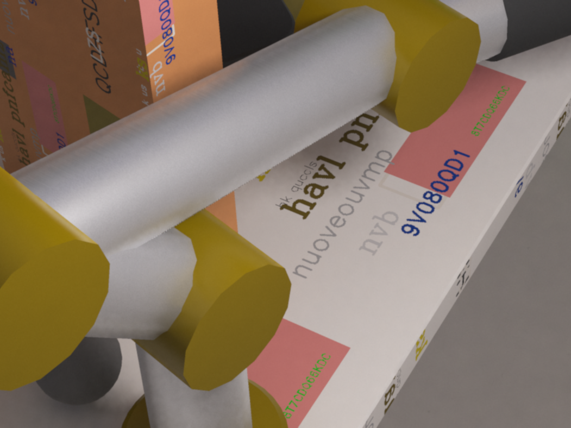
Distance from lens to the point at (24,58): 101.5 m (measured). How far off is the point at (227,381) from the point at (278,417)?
Around 12.5 cm

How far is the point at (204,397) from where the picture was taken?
Around 89.4 cm

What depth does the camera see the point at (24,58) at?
About 101.5 cm, going by the photo. Is 101.5 m a typo?

